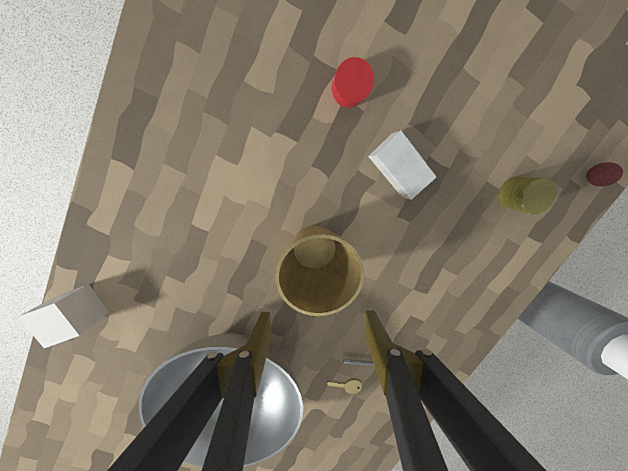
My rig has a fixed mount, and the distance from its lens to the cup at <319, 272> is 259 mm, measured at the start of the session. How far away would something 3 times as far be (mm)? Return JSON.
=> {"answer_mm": 777}
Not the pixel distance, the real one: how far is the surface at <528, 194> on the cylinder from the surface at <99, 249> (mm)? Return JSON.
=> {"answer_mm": 432}
